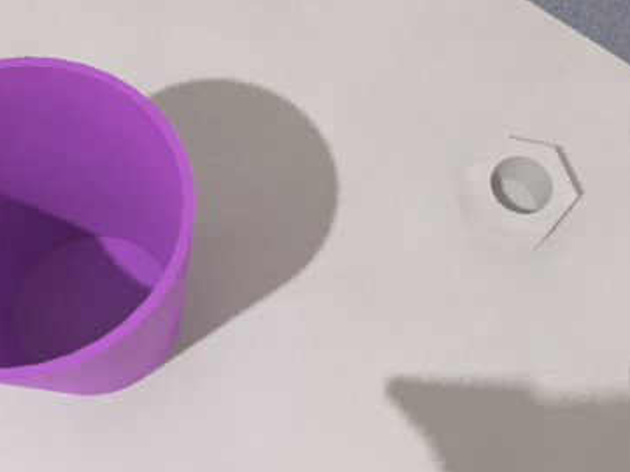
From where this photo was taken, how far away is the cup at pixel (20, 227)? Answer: Looks like 27.7 cm.
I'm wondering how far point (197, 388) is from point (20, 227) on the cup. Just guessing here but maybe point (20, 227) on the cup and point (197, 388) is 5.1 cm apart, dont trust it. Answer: About 8.5 cm, straight-line.
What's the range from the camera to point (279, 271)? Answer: Somewhere near 30.5 cm.
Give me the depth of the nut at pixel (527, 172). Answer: 31.6 cm from the camera.
